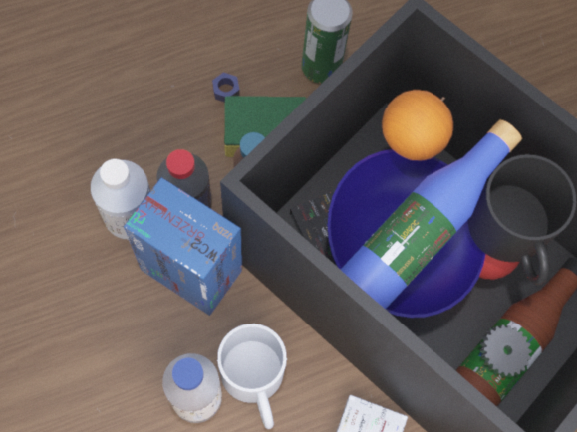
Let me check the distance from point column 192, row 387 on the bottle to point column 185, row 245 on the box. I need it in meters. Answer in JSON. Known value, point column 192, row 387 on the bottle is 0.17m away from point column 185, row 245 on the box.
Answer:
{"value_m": 0.17}
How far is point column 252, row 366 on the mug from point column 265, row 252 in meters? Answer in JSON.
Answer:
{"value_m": 0.186}
